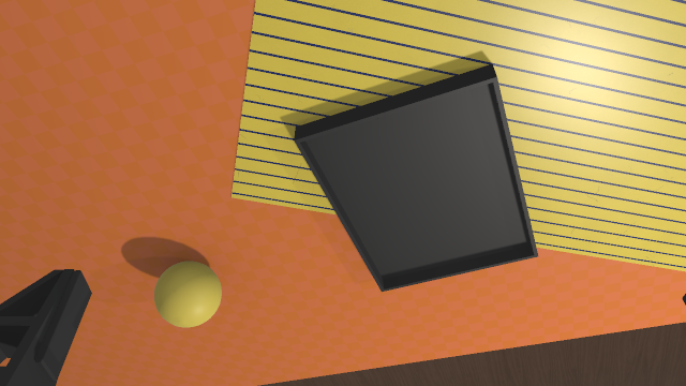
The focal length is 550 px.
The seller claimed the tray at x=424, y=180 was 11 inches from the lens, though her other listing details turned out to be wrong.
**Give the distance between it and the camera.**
Approximately 11.5 inches.

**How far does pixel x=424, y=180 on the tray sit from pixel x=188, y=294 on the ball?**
Approximately 5.9 inches.

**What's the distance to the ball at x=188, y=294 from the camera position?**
Approximately 12.5 inches.

